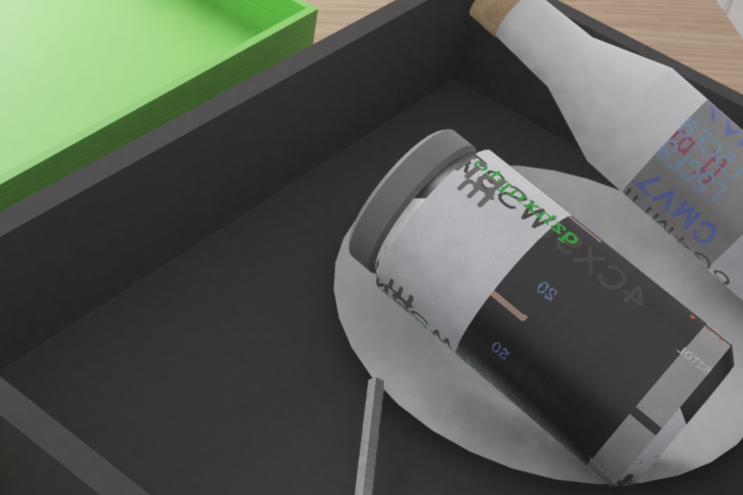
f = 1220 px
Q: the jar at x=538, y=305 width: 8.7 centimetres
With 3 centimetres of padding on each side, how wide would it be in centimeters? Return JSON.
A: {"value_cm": 14.7}
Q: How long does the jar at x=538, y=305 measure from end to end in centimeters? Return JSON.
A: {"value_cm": 18.2}
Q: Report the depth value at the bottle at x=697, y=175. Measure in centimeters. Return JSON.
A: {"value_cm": 68.4}
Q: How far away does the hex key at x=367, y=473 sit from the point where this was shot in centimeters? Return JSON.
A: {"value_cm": 58.1}
